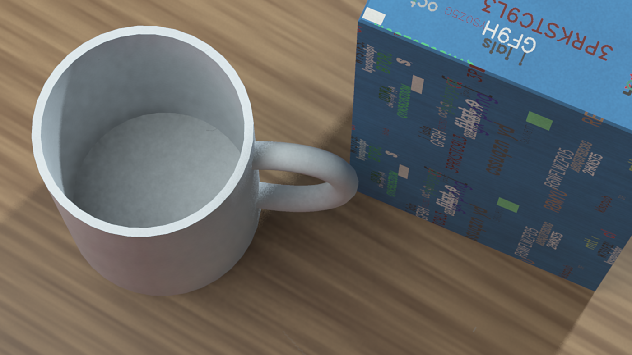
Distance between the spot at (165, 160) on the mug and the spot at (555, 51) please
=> 22 centimetres.
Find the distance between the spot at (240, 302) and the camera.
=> 71.1 centimetres.
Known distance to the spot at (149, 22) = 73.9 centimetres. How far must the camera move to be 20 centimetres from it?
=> 53.9 centimetres.
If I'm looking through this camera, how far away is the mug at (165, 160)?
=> 71.9 centimetres.
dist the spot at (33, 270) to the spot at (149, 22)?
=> 10.9 centimetres.
